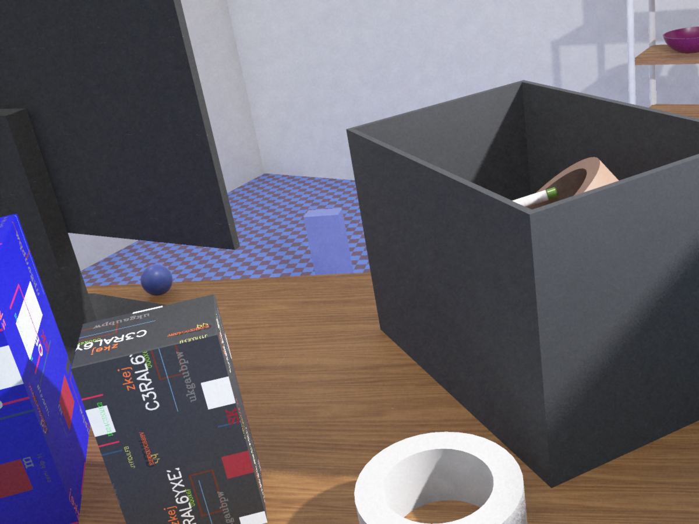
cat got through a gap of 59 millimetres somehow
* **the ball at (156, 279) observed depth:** 1010 millimetres
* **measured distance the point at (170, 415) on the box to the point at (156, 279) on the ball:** 466 millimetres
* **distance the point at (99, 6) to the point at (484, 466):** 498 millimetres
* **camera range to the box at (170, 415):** 567 millimetres
